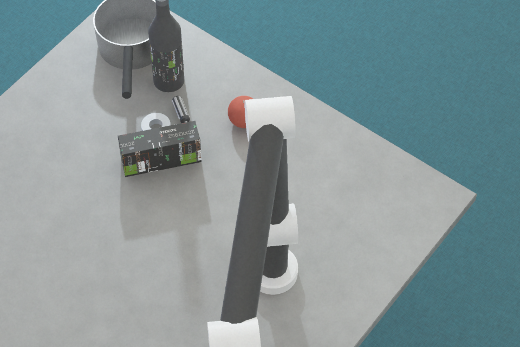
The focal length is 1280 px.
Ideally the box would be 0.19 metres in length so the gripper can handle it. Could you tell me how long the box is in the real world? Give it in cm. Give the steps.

Distance ~ 290.3 cm
Edges: (121, 156), (200, 140)
Span in pixels = sqrt((200 - 121)**2 + (156 - 140)**2) = 81 px
Real span = distance * span in pixels / focal length = 290.3 * 81 / 1280 = 18.4 cm
